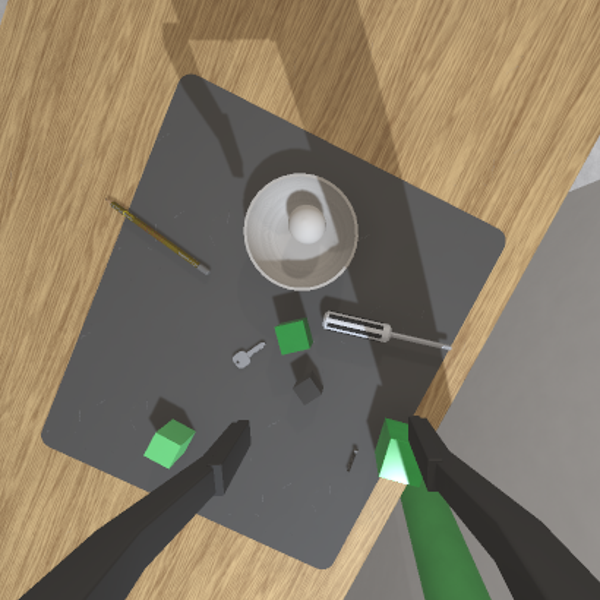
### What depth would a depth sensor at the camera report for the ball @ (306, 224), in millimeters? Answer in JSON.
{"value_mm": 292}

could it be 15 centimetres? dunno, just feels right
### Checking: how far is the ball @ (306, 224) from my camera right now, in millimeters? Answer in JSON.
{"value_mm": 292}

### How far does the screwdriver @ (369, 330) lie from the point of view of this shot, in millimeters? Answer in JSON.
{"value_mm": 308}

